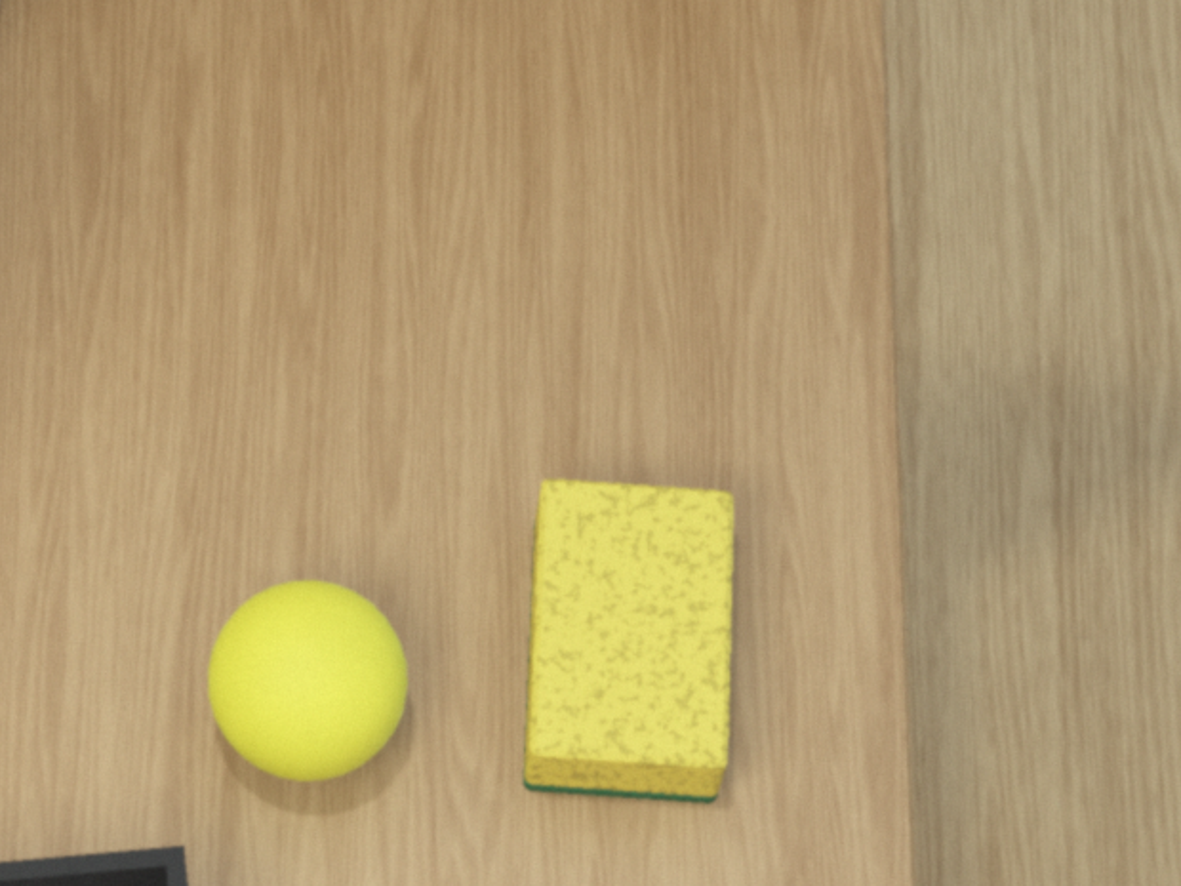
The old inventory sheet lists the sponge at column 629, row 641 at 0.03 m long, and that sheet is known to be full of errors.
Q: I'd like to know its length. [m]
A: Roughly 0.11 m.
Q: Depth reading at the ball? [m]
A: Roughly 1.72 m.
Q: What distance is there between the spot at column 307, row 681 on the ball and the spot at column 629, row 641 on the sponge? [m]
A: Roughly 0.12 m.
